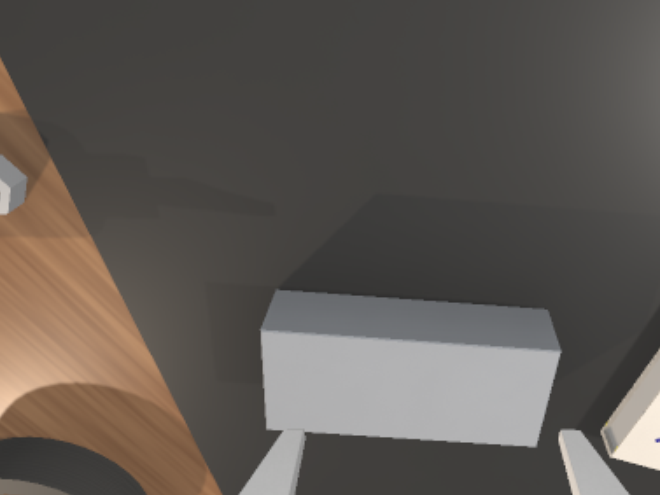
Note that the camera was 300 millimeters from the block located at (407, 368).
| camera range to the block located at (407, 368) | 300 millimeters. |
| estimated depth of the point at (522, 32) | 245 millimeters. |
